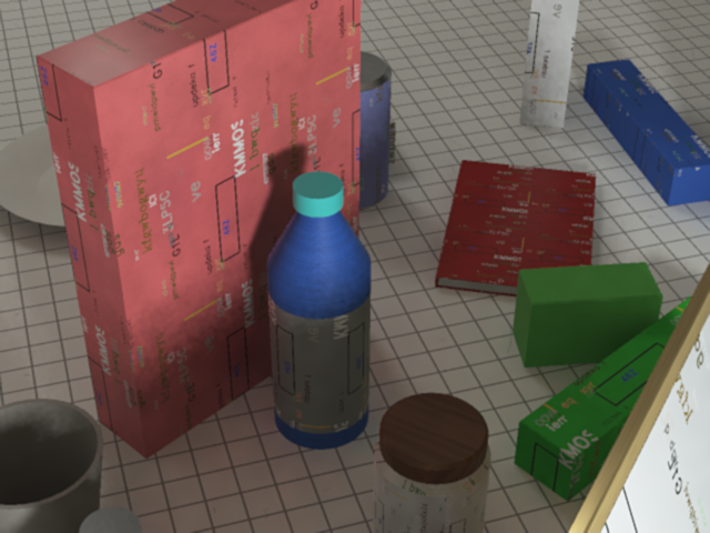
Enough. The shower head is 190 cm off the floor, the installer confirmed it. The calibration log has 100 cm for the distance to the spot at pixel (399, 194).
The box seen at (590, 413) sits 74 cm from the camera.
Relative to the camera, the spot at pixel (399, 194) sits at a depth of 100 cm.
